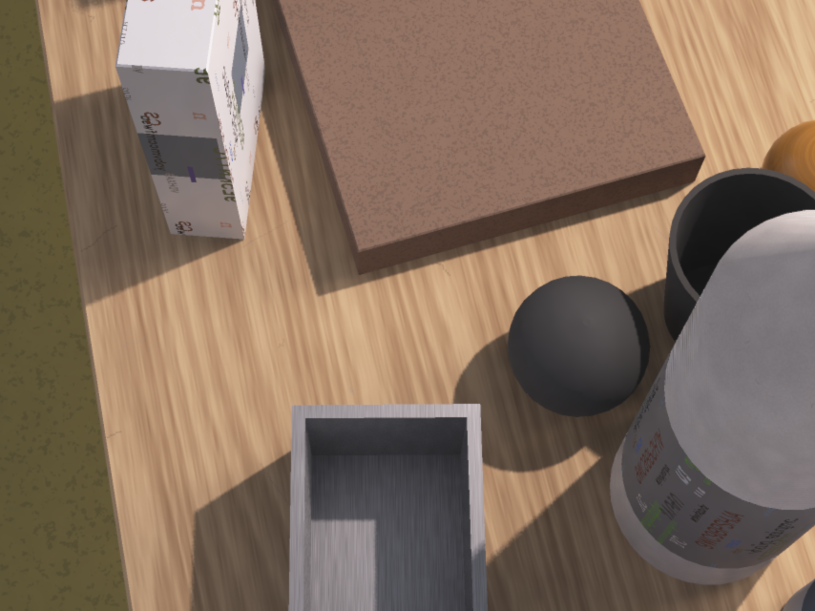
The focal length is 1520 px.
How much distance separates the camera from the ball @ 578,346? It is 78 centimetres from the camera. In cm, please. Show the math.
Distance from the camera ≈ 78.0 cm (given)
Answer: 78.0 cm
